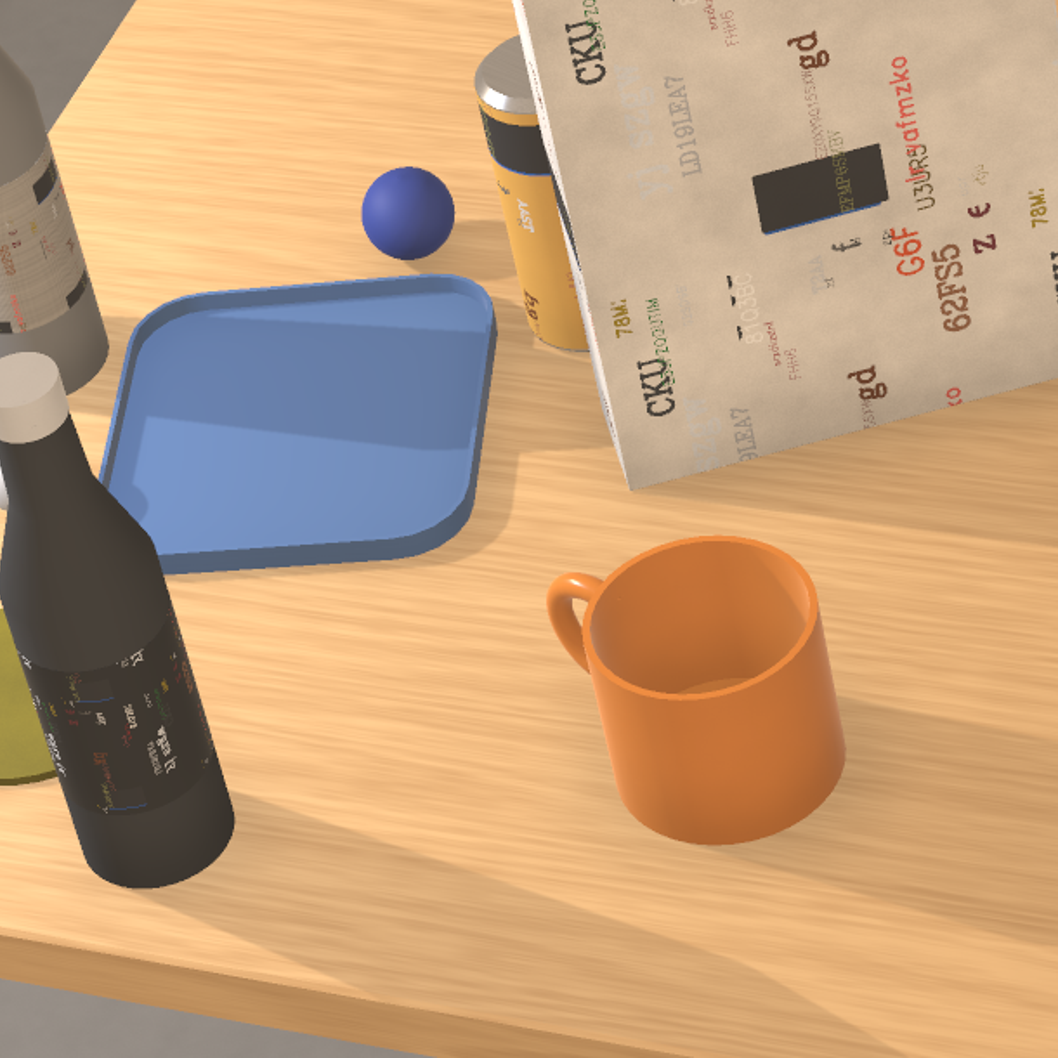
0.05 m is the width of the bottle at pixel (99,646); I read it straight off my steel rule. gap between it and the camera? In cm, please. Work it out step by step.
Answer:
Real size = 5.0 cm (from the question)
Edge pixels: (14, 644), (169, 594)
Apparent size = √((169 − 14)² + (644 − 594)²) = 163 px
Focal length ≈ 5220 px
Distance from the camera = focal length × real size / apparent size = 5220 × 5.0 / 163 = 160.1 cm
